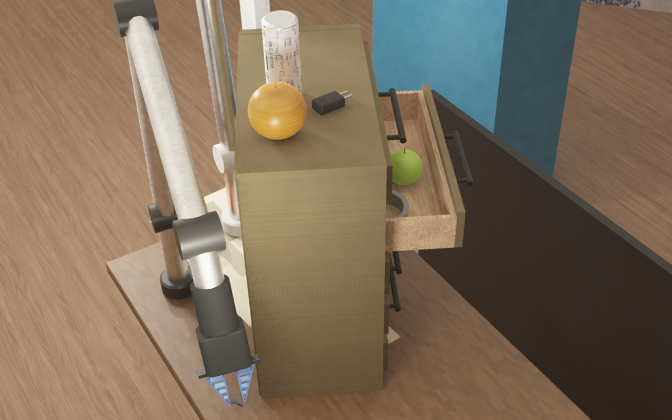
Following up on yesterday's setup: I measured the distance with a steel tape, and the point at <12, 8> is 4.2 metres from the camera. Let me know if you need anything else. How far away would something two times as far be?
That comes to 8.4 metres.
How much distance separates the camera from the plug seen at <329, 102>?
That's 1.35 metres.
